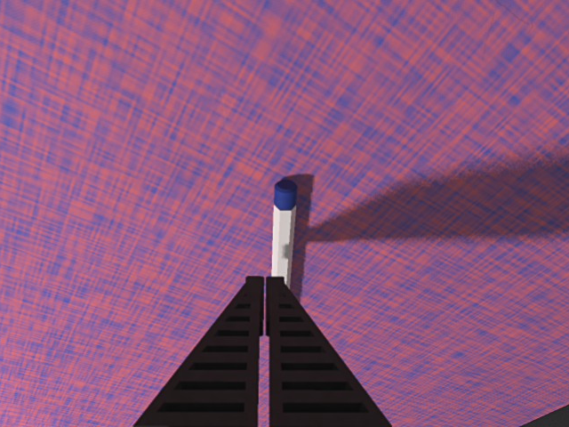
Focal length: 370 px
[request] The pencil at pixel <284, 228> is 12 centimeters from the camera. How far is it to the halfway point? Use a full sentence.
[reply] It works out to 6 centimeters.
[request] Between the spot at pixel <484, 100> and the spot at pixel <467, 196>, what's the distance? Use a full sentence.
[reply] Measured in 3D, the distance from the spot at pixel <484, 100> to the spot at pixel <467, 196> is 3.3 centimeters.
